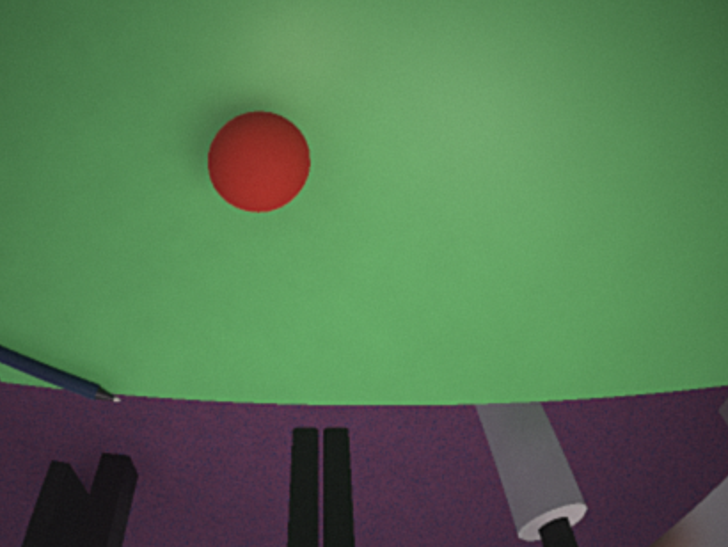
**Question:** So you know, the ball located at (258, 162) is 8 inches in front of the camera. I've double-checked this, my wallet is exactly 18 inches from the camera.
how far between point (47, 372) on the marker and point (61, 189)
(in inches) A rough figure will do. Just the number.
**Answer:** 7

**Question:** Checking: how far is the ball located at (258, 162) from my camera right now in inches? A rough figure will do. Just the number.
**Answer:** 8

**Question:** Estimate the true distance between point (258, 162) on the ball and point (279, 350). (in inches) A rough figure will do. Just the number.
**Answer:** 7

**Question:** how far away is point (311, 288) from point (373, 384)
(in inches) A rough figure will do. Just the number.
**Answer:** 5

